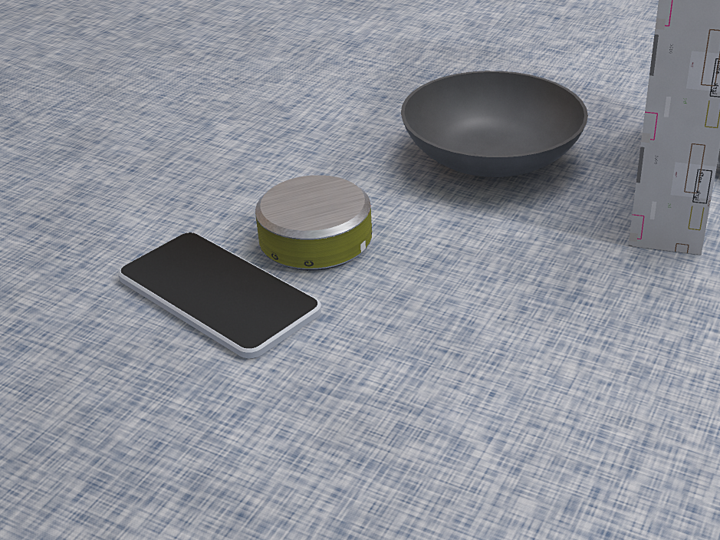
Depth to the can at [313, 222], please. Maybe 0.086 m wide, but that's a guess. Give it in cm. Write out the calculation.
Actual size: about 8.2 cm
Endpoints: (257, 228), (370, 217)
Apparent size = sqrt((370 - 257)^2 + (228 - 217)^2) = 114 px
Focal length: about 1020 px
Depth = focal length * actual size / apparent size = 1020 * 8.2 / 114 = 73.4 cm
